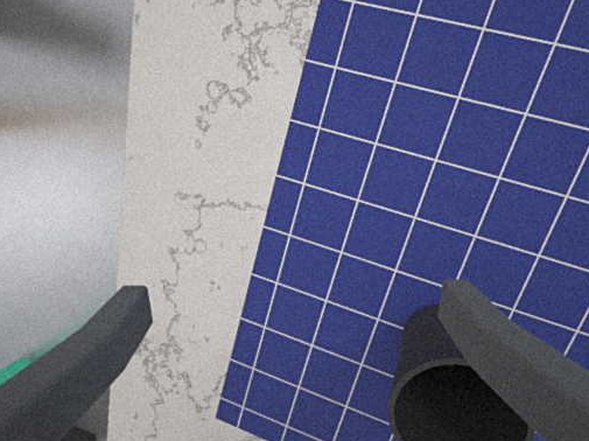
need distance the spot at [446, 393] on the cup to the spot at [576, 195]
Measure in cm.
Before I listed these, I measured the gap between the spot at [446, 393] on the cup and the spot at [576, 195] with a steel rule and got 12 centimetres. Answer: 12 centimetres
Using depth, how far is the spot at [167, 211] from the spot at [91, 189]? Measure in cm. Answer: Straight line: 77.9 centimetres.
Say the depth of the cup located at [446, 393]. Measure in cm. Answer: The depth is 19.7 centimetres.
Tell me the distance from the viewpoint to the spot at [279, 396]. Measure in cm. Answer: It's 25.2 centimetres away.
